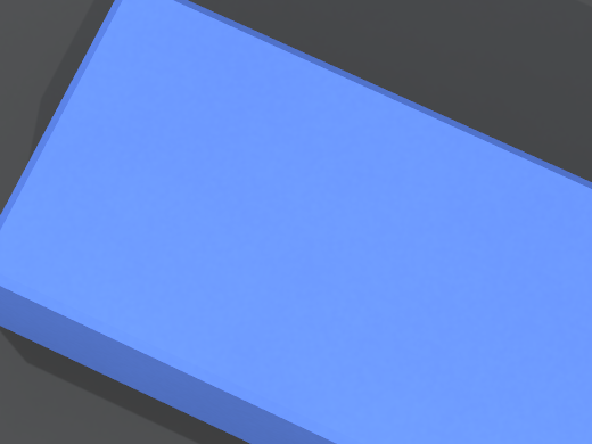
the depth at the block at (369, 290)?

29.6 centimetres

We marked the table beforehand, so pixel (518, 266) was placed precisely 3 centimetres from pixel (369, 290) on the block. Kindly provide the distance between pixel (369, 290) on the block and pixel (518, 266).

3 centimetres

